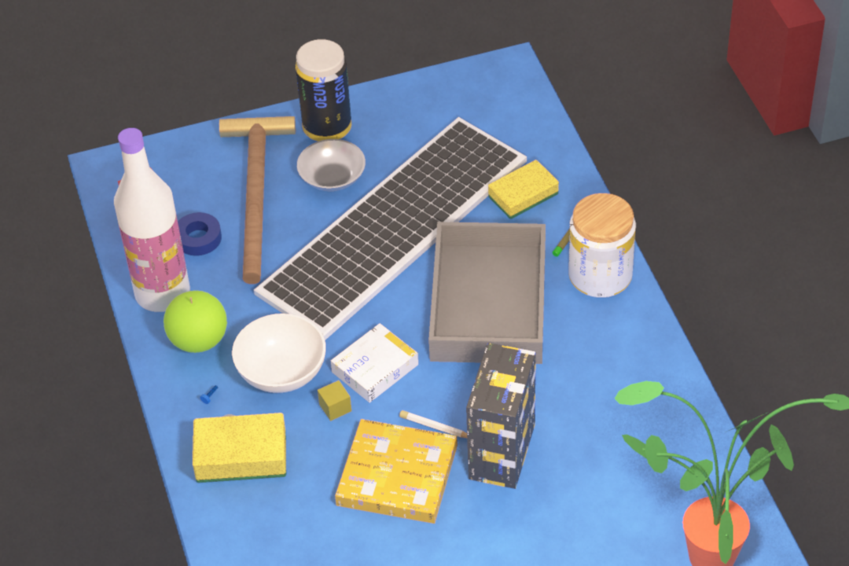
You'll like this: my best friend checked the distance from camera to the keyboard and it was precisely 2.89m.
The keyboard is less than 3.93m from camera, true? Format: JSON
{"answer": true}
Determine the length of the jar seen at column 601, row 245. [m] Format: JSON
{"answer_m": 0.15}
